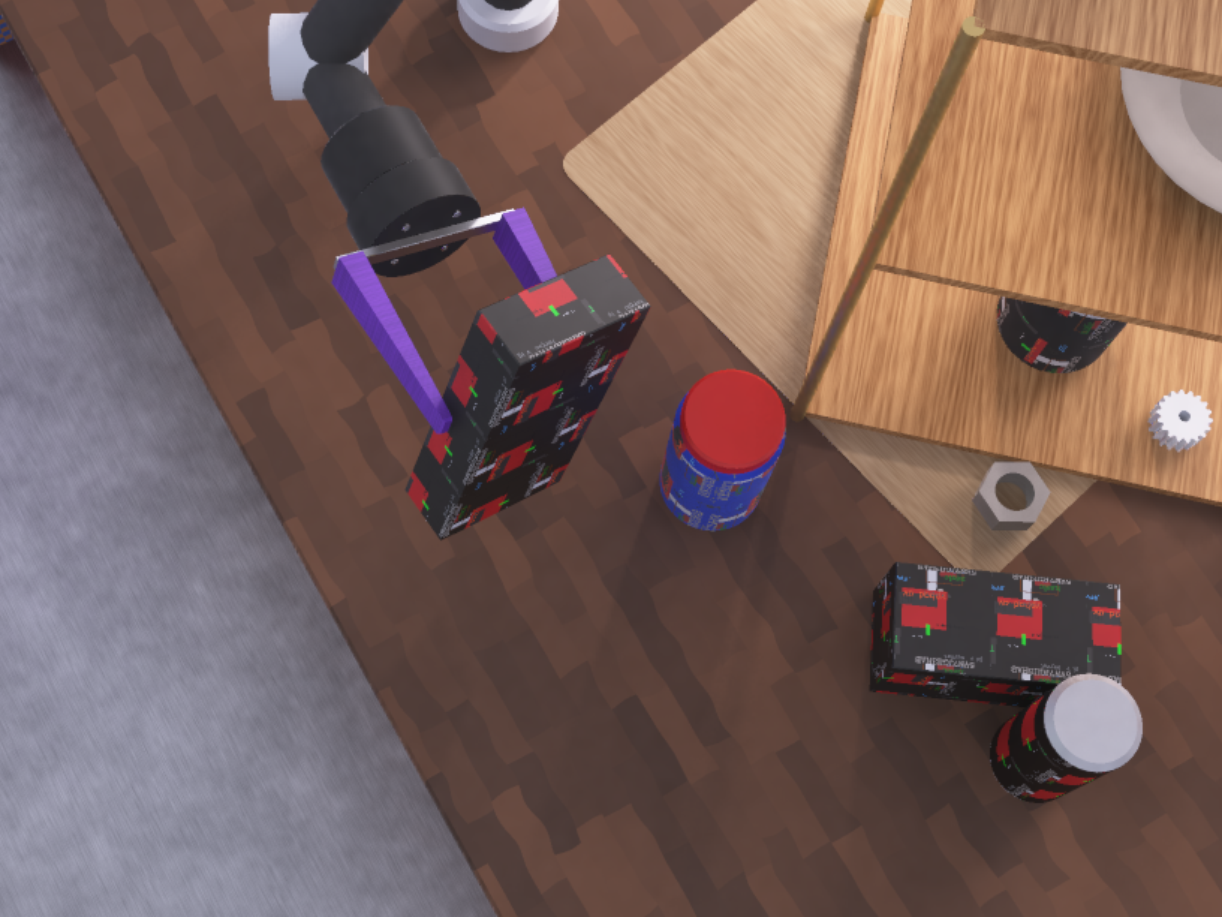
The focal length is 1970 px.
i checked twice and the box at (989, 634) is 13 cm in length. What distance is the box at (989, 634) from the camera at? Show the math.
Physical size = 13.0 cm, as given
Edge pixels: (871, 625), (1119, 650)
Size in pixels = √((1119 - 871)² + (650 - 625)²) = 249 px
Depth = focal length · physical size / size in pixels = 1970 · 13.0 / 249 = 102.9 cm
